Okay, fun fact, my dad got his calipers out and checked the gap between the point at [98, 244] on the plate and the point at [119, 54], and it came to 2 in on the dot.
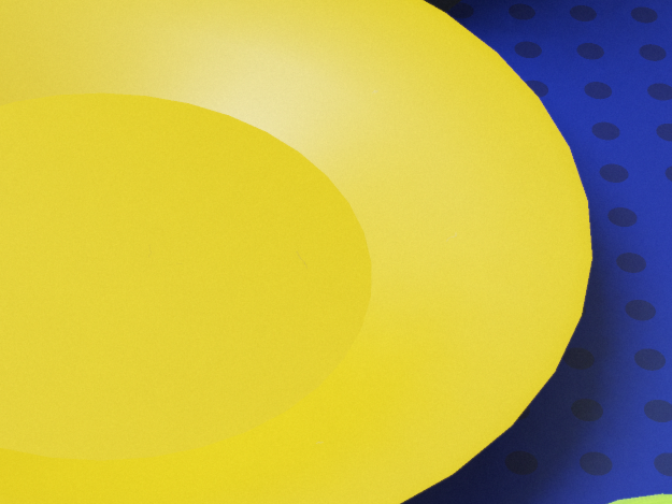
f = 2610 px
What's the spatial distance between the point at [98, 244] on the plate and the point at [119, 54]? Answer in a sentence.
The point at [98, 244] on the plate and the point at [119, 54] are 2 in apart.
